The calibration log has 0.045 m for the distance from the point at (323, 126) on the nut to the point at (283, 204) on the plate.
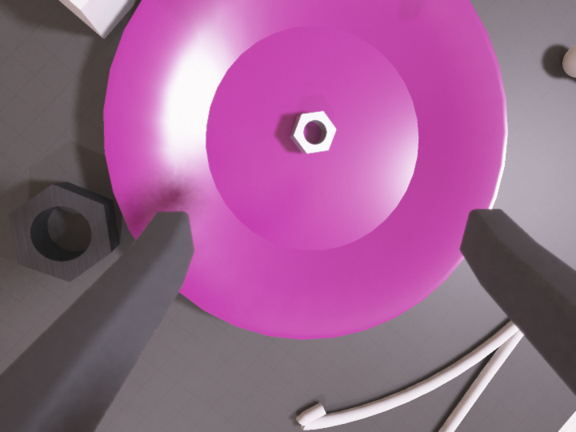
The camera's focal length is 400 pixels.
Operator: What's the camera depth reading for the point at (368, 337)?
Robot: It's 0.239 m away.
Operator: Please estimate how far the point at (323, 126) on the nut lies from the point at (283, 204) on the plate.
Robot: Straight line: 0.045 m.
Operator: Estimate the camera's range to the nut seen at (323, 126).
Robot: 0.205 m from the camera.
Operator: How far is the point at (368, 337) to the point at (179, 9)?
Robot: It comes to 0.199 m.
